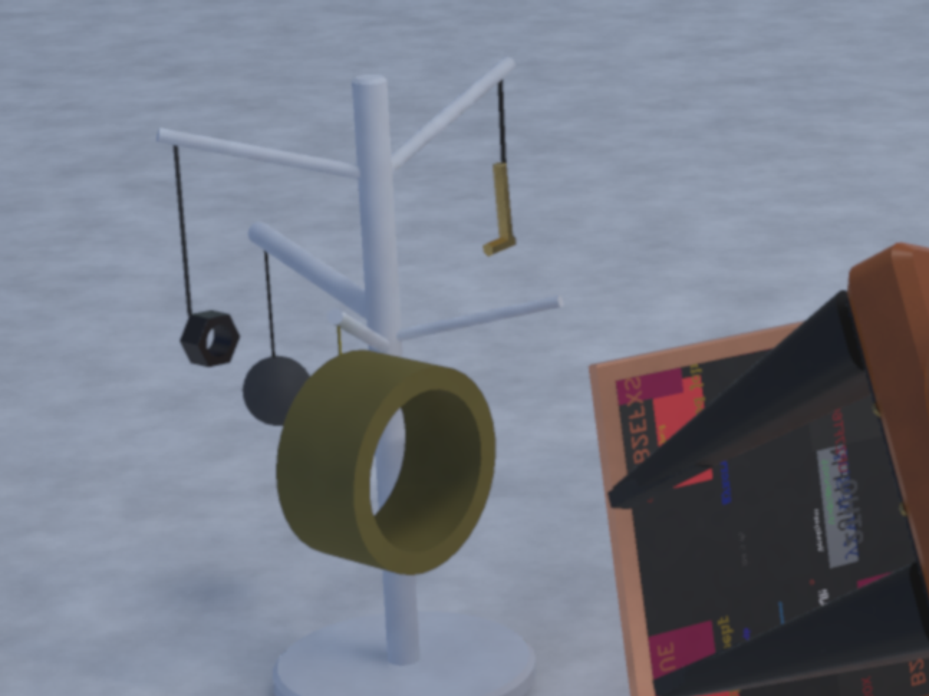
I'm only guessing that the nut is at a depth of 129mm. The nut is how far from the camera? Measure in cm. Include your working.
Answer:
Real size ≈ 2.9 cm
Edges: (184, 328), (235, 348)
Size in pixels = √((235 - 184)² + (348 - 328)²) = 55 px
Focal length ≈ 2670 px
Distance = focal length · real size / size in pixels = 2670 · 2.9 / 55 = 140.8 cm
